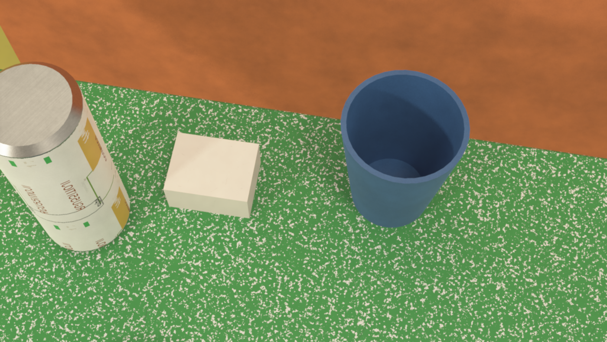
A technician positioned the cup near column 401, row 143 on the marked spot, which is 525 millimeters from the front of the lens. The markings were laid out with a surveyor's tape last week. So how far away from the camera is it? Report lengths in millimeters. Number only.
525
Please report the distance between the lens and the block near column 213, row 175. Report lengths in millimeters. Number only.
511
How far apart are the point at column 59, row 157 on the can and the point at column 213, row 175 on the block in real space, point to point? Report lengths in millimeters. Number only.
119
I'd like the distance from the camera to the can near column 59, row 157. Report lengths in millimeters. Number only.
410
